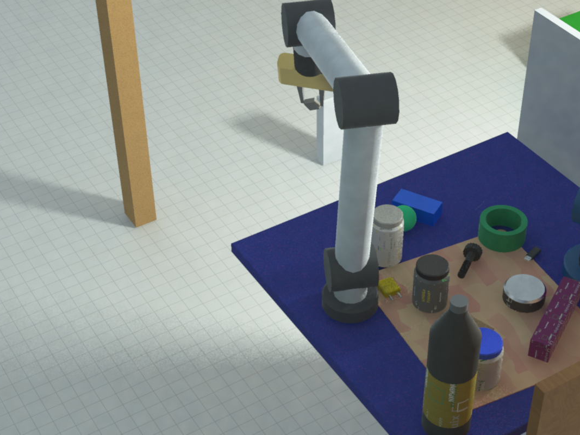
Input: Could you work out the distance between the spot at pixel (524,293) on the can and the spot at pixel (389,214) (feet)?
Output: roughly 1 foot
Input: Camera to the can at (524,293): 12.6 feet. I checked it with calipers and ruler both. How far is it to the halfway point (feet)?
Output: 6.3 feet
